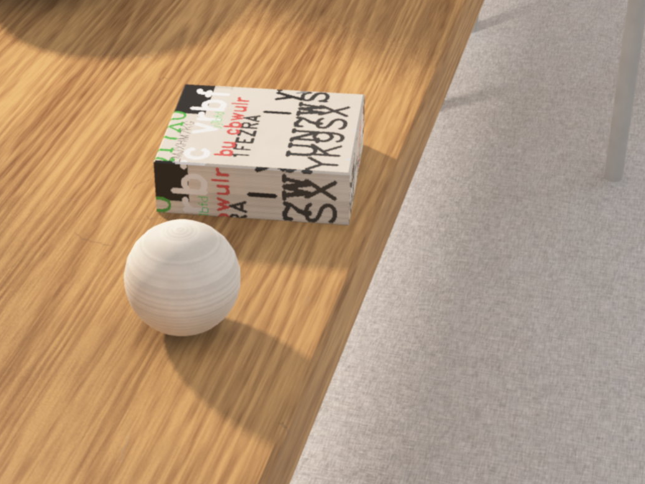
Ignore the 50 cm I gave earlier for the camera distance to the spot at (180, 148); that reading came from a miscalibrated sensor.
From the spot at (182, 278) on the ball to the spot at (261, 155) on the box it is 10 cm.
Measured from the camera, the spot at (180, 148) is 61 cm away.
